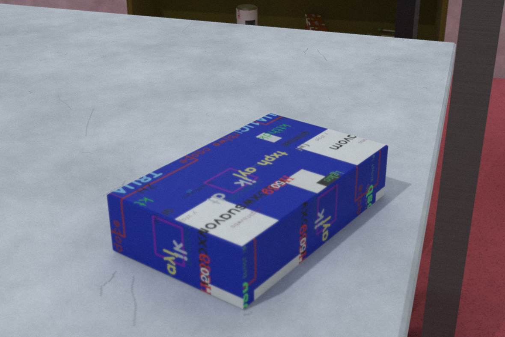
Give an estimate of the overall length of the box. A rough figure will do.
13 cm
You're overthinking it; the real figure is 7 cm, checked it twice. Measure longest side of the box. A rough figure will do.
7 cm
